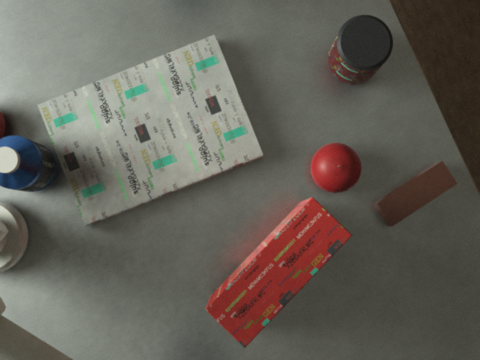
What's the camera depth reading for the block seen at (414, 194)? Looks like 117.9 centimetres.
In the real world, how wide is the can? Approximately 6.4 centimetres.
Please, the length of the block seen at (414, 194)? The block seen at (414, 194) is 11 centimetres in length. The answer is 11 centimetres.
